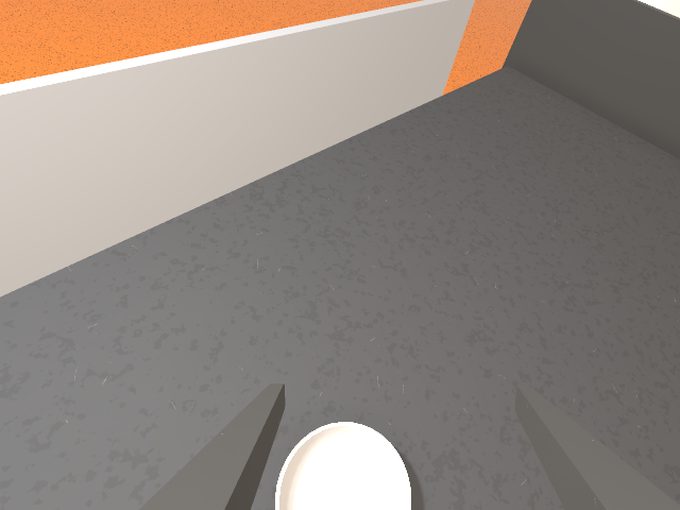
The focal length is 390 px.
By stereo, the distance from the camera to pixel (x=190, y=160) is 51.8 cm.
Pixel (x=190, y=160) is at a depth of 51.8 cm.
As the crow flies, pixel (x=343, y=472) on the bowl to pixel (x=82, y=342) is 21.2 cm.
